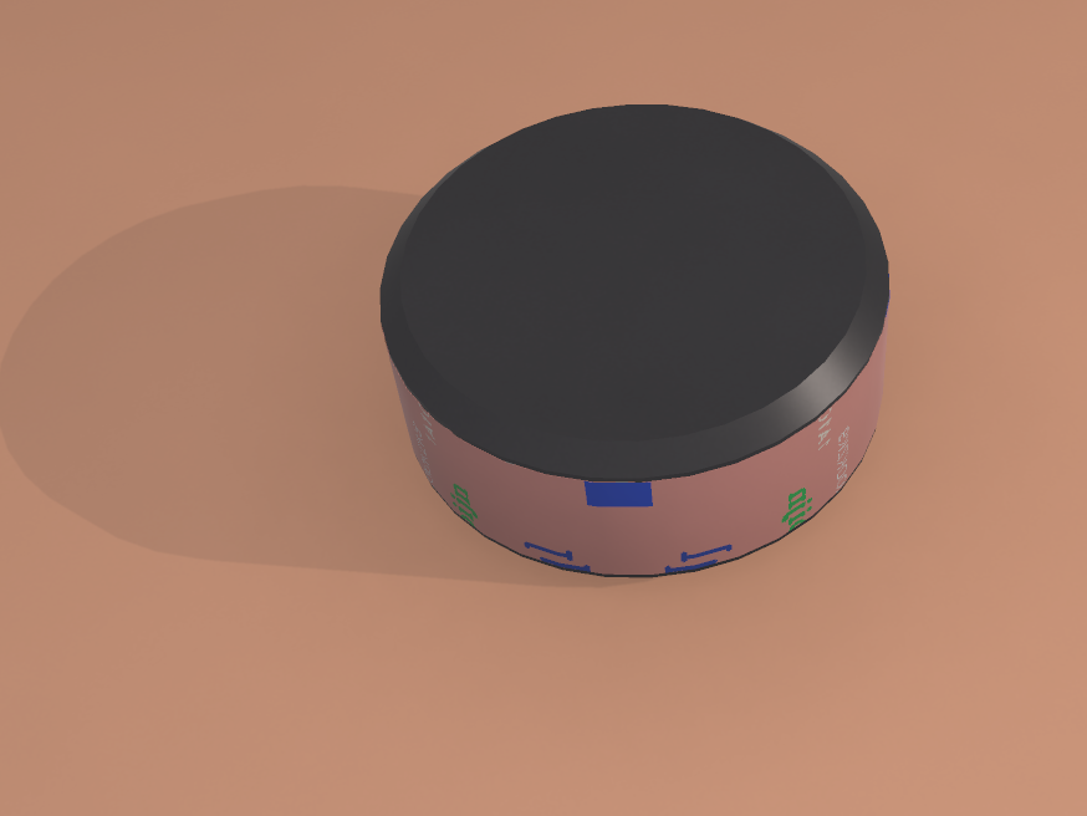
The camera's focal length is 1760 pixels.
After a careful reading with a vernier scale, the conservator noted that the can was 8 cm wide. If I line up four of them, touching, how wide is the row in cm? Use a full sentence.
It works out to 32cm.
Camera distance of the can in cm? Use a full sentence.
The range from the camera to the can is 27.7cm.
